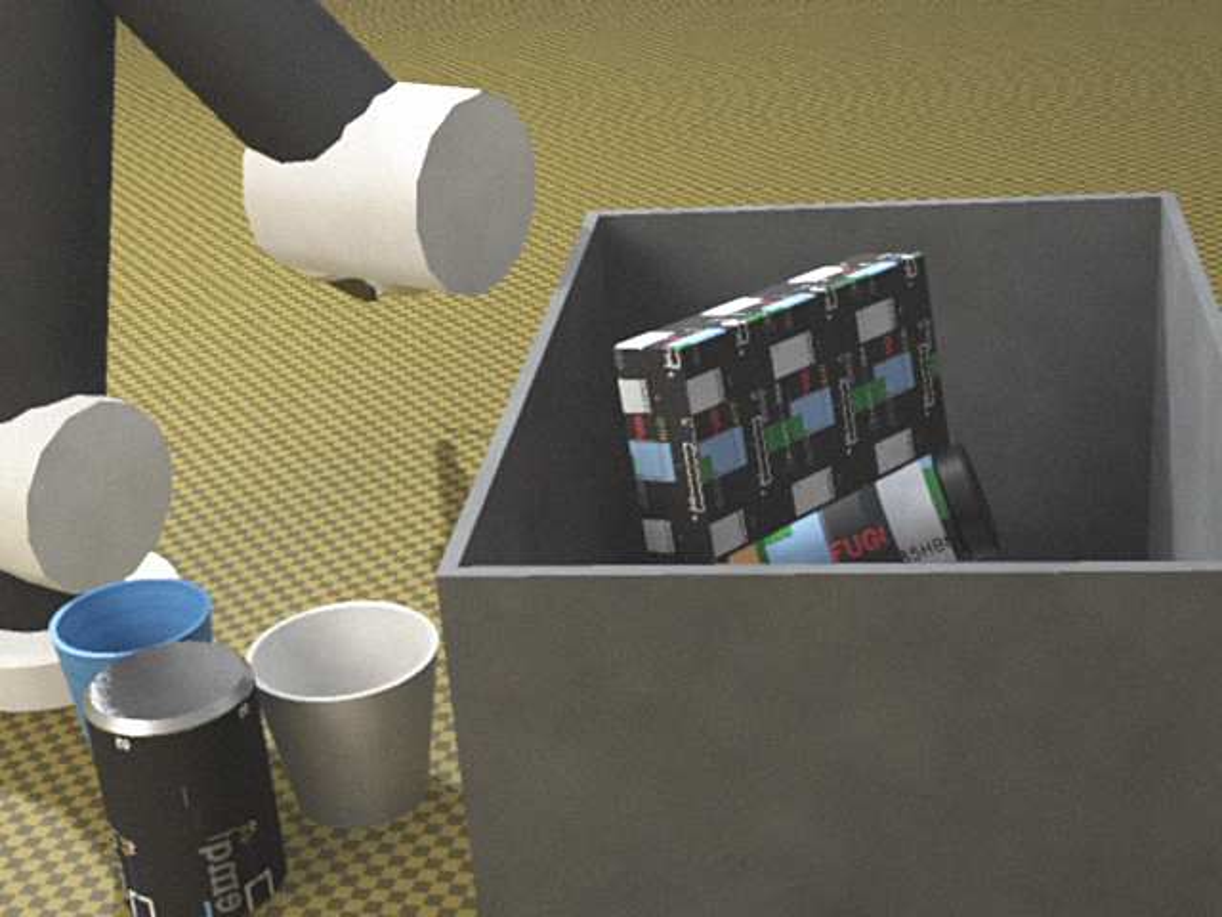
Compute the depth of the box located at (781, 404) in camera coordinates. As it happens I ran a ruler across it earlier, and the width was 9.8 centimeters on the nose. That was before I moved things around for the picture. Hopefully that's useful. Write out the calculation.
True span = 9.8 cm (from the question)
Edges: (746, 296), (825, 507)
Apparent span = sqrt((825 - 746)^2 + (507 - 296)^2) = 225 px
Focal length ≈ 2050 px
Depth = focal length * true span / apparent span = 2050 * 9.8 / 225 = 89.3 cm
